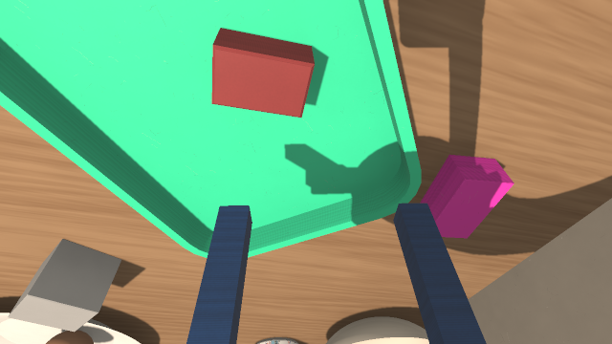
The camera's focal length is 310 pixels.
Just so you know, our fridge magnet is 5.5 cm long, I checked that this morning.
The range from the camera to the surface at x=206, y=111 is 16.5 cm.
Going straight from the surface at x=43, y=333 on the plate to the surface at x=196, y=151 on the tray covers 34.1 cm.
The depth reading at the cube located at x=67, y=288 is 22.2 cm.
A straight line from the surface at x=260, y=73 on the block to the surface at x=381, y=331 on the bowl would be 30.5 cm long.
